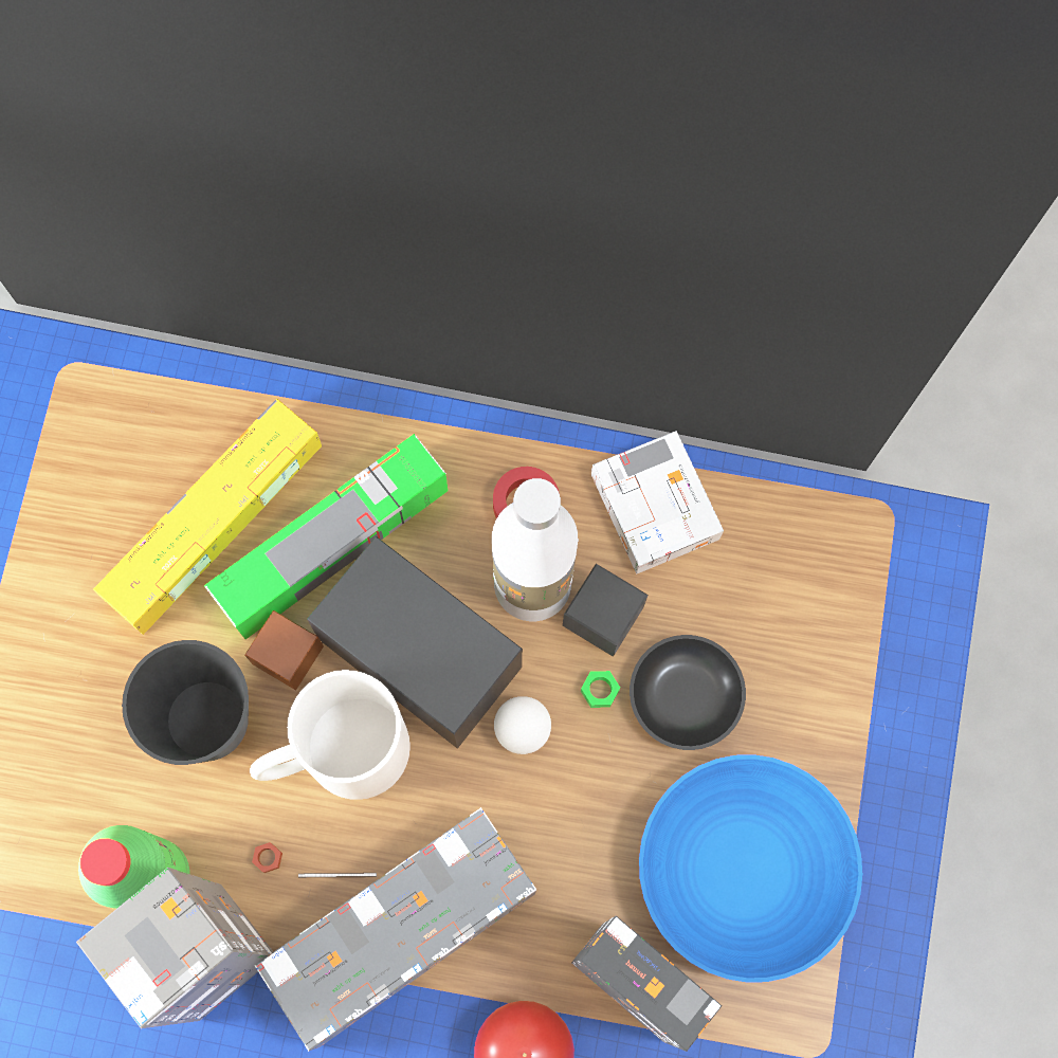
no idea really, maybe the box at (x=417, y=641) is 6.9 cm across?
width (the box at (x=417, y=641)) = 8.2 cm
